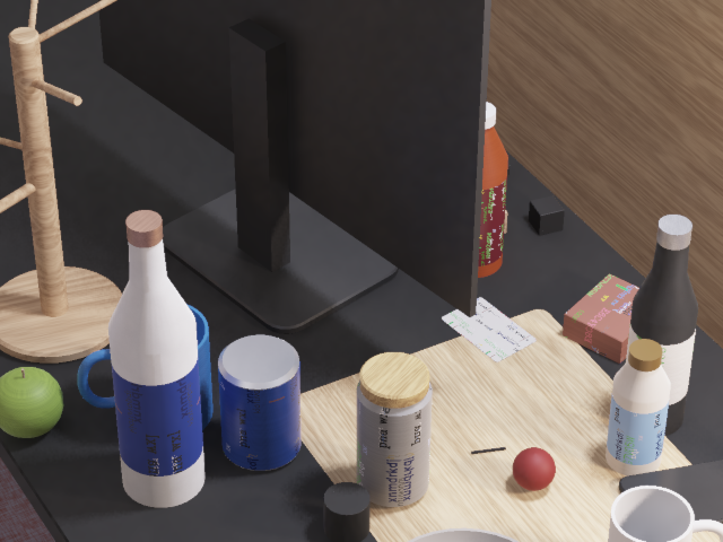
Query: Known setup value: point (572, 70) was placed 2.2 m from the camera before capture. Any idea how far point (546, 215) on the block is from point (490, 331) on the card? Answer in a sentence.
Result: Measured point to point, point (546, 215) on the block and point (490, 331) on the card are 0.15 m apart.
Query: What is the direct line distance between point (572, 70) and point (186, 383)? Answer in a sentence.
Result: Measured in 3D, the distance from point (572, 70) to point (186, 383) is 0.71 m.
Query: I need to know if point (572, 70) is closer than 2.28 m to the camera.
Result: yes
